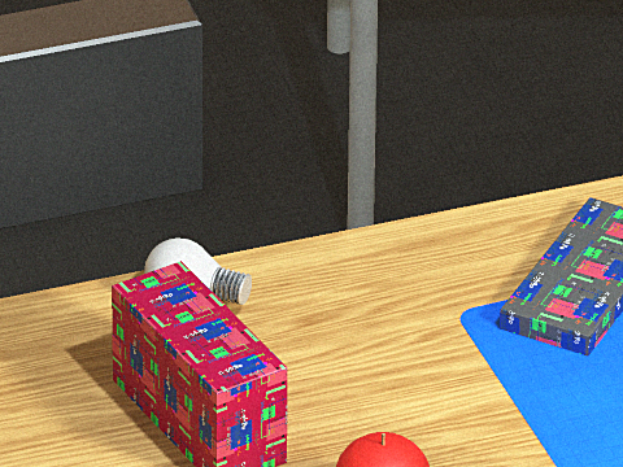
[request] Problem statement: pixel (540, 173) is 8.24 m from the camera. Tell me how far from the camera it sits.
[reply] 8.24 m
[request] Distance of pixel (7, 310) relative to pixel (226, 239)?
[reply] 2.11 m
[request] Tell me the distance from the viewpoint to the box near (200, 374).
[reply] 5.73 m
